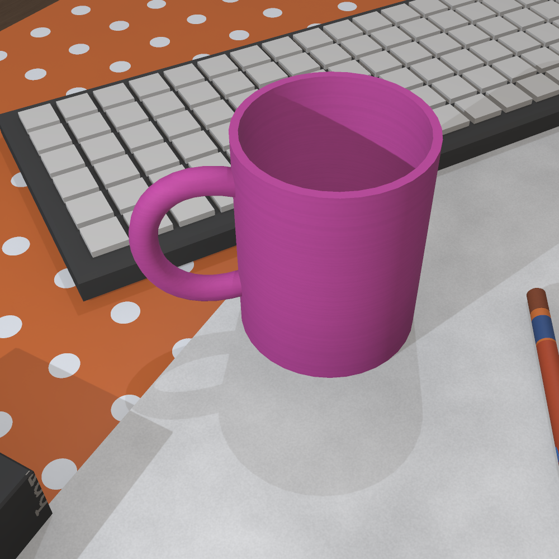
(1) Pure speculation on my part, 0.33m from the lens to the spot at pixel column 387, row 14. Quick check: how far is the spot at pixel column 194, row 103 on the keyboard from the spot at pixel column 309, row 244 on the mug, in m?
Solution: Approx. 0.171m
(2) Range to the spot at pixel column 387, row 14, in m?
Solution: Approx. 0.45m
